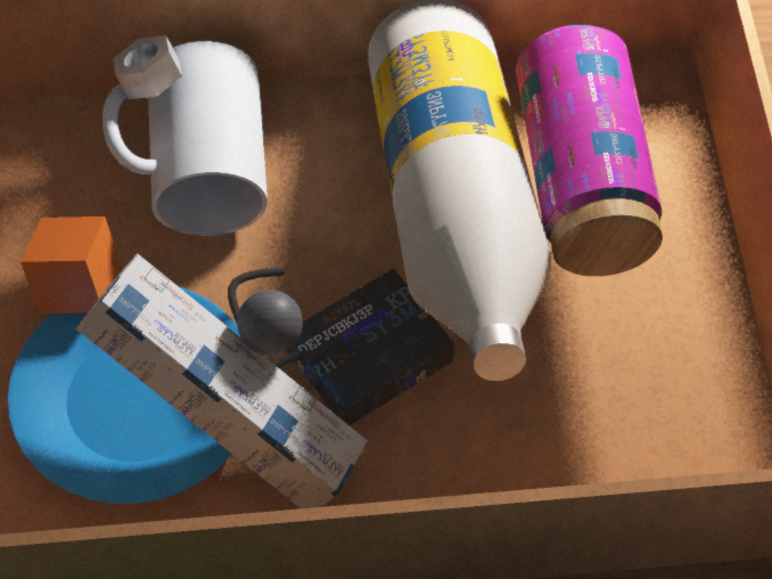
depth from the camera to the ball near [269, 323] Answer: 1023 mm
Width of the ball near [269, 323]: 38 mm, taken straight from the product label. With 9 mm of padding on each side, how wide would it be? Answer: 56 mm
